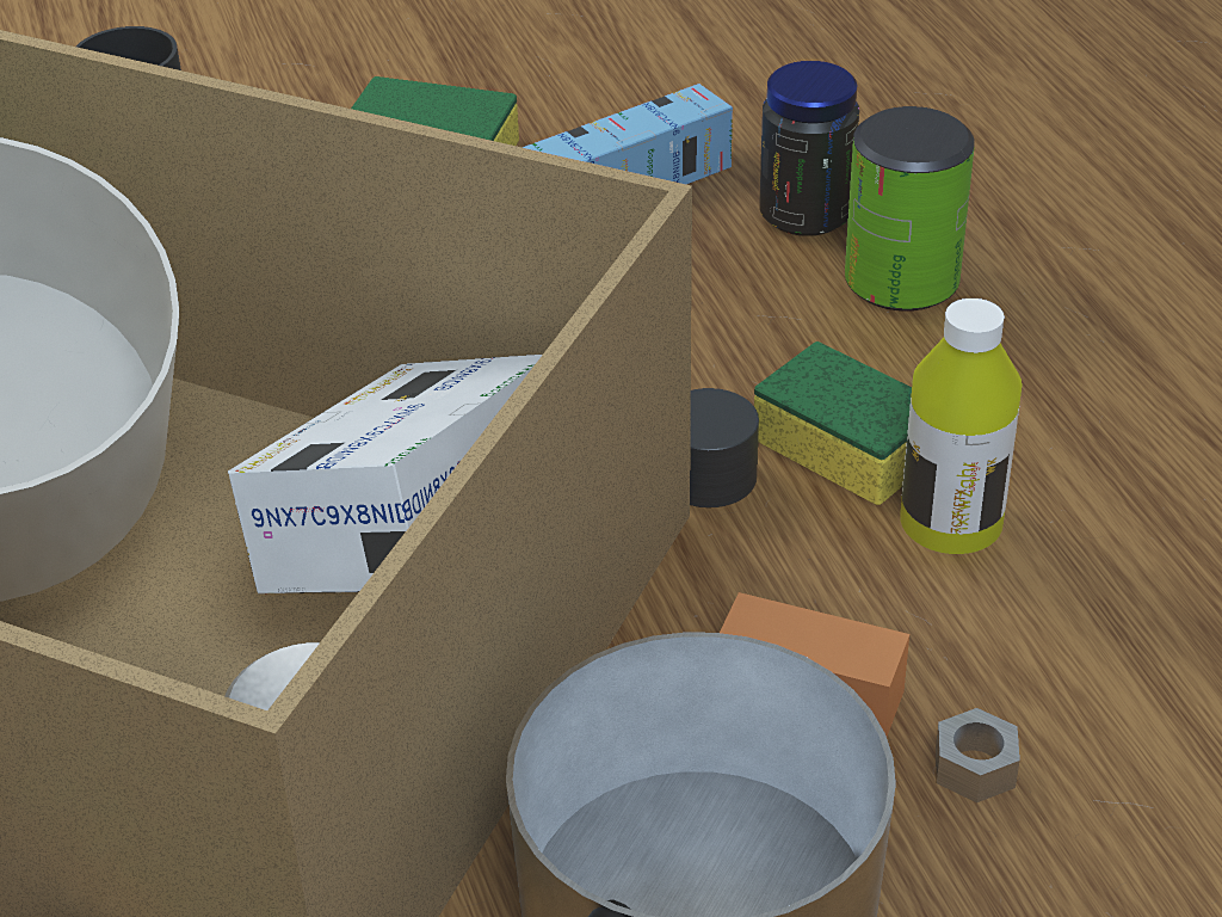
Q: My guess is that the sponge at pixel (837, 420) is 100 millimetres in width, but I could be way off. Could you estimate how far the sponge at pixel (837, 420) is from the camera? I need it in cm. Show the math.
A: Physical span ≈ 9.4 cm
Endpoints: (764, 381), (905, 451)
Span in the image = sqrt((905 - 764)^2 + (451 - 381)^2) = 157 px
Focal length ≈ 2110 px
Depth = focal length * physical span / span in the image = 2110 * 9.4 / 157 = 126.3 cm
